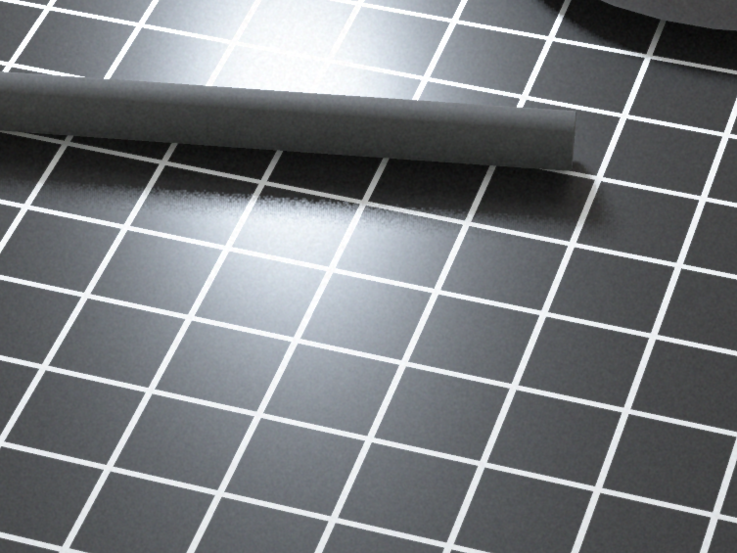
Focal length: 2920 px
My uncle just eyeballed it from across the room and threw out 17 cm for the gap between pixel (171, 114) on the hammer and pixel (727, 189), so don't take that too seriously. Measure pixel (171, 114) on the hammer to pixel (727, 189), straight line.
23.3 cm
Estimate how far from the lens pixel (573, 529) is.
106.7 cm
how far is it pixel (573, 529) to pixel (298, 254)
18.5 cm
